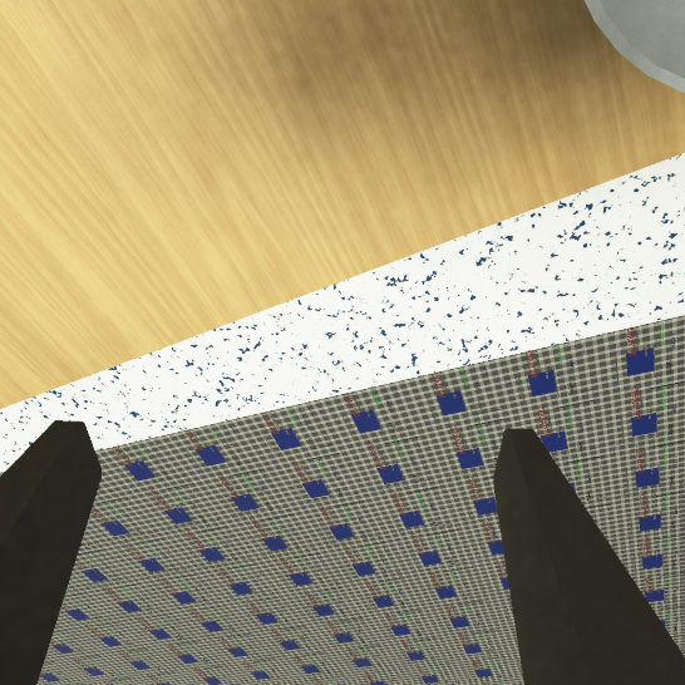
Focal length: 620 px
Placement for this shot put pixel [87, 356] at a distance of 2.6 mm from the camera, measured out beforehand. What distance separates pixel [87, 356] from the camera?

2.6 mm can't be right. It looks like about 283 mm.

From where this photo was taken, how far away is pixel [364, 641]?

around 2442 mm

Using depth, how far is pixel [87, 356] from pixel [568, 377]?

around 1407 mm

